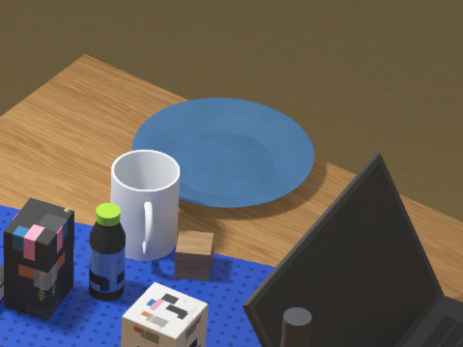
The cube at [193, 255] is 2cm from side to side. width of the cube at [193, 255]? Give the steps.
Physical size = 2.0 cm (from the question)
No estimate is needed, so the answer is 2.0 cm.
